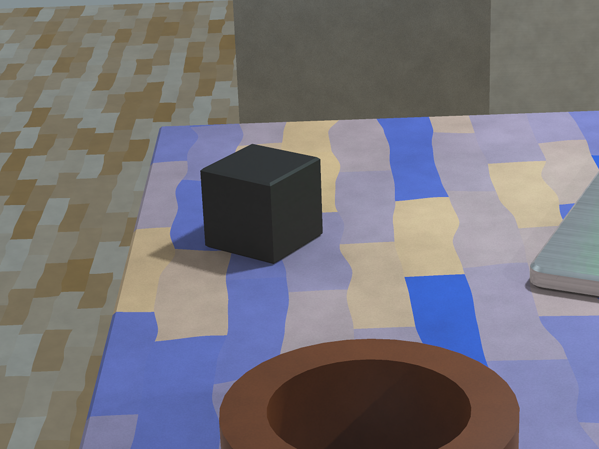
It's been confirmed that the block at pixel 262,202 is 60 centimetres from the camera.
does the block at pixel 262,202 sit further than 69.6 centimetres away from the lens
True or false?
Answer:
false
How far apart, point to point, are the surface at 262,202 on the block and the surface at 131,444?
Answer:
roughly 14.9 centimetres
